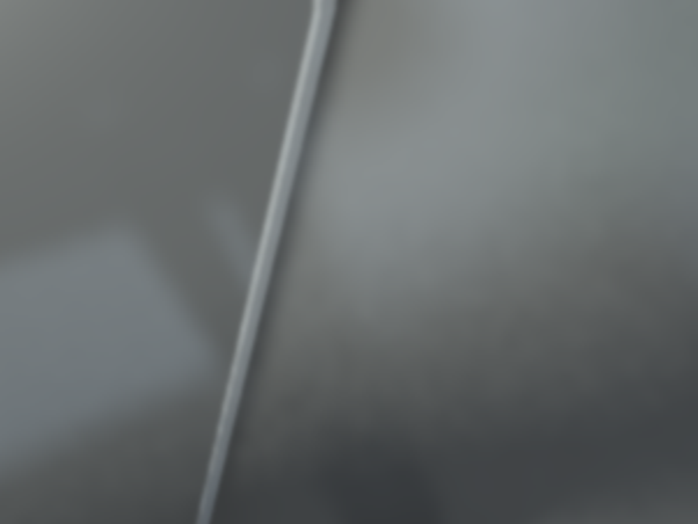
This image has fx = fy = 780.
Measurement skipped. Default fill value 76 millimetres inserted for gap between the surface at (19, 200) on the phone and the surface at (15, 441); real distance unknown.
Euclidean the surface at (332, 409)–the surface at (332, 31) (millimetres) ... 51
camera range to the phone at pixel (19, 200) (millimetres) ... 60
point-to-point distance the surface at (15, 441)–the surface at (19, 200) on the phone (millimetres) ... 29
